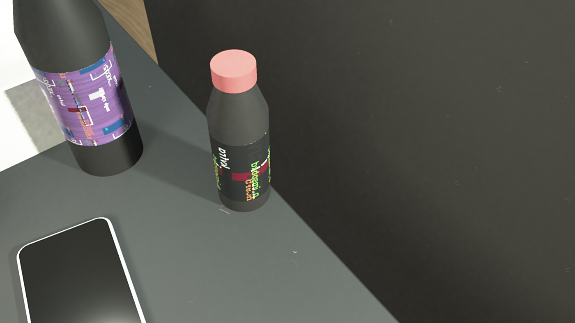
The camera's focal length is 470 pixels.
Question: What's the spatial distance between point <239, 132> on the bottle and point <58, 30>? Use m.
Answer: 0.137

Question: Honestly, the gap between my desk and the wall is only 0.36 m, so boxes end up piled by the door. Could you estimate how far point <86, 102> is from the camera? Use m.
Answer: 0.356

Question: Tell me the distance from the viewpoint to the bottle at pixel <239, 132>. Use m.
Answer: 0.325

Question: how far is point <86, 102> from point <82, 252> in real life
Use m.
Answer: 0.115

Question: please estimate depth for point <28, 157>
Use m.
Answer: 0.432

